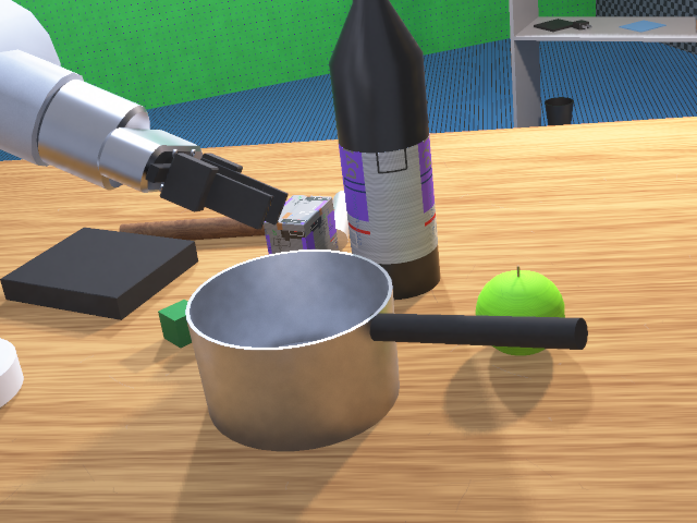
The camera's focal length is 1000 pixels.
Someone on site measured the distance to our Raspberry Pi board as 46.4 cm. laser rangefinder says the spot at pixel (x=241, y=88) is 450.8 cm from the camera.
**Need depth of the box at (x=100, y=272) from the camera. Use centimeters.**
105.9 cm

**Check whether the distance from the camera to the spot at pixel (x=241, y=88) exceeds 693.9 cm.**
No

